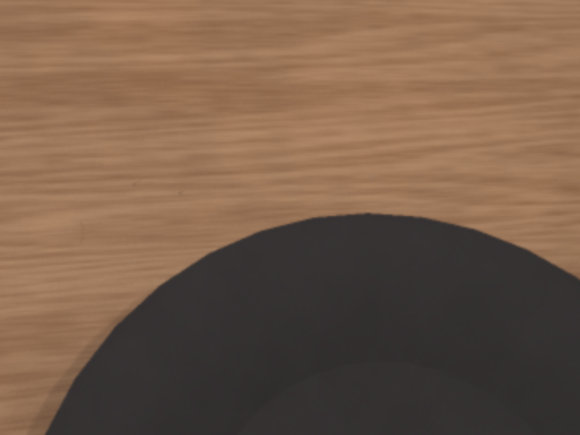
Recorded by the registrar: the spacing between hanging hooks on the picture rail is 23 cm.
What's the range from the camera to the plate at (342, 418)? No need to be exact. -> The plate at (342, 418) sits about 20 cm away.
